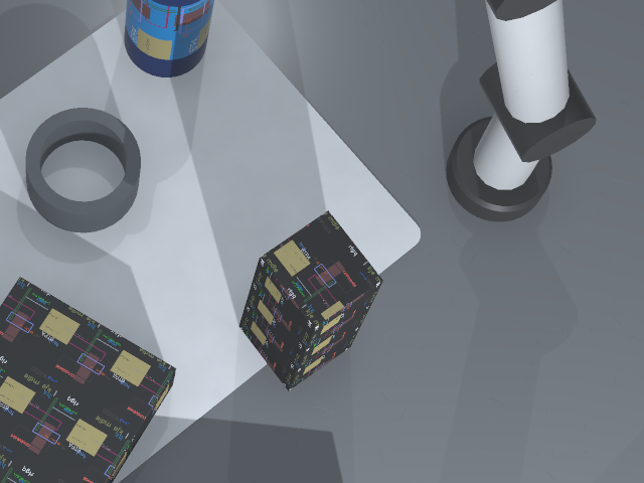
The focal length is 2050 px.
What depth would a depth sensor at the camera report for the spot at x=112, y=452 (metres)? 1.7 m
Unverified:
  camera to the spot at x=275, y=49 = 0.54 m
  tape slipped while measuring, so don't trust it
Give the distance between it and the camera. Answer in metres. 1.9 m
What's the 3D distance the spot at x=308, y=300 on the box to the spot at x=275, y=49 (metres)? 0.36 m
